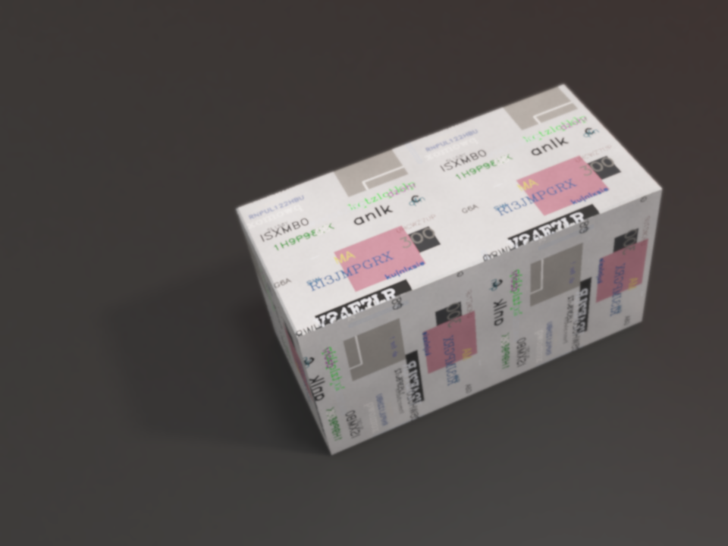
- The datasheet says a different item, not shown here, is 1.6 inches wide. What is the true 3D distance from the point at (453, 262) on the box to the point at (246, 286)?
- 5 inches
